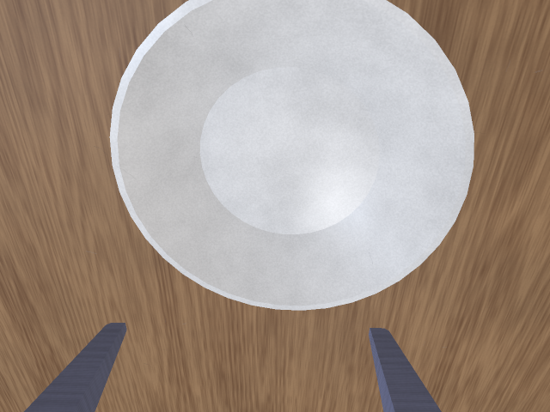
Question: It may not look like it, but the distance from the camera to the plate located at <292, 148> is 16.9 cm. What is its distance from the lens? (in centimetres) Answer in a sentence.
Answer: The camera is separated from the plate located at <292, 148> by 16.9 cm.

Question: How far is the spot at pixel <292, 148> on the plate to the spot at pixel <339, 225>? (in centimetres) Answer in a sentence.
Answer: The direct distance between the spot at pixel <292, 148> on the plate and the spot at pixel <339, 225> works out to 4.4 cm.

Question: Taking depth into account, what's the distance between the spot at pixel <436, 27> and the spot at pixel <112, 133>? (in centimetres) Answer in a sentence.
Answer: Between the spot at pixel <436, 27> and the spot at pixel <112, 133>, the distance is 12.9 cm.

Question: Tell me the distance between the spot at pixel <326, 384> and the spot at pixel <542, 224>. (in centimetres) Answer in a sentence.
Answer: A string stretched from the spot at pixel <326, 384> to the spot at pixel <542, 224> would measure 15.7 cm.

